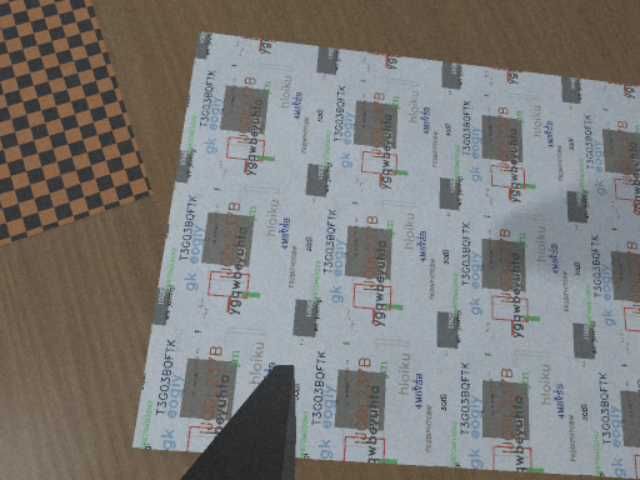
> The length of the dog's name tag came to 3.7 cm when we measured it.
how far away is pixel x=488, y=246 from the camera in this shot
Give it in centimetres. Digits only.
21.2
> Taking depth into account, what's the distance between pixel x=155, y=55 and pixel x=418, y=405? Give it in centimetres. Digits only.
22.3
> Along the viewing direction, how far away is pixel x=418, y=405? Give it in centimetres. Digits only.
19.3
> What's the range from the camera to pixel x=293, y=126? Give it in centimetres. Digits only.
21.6
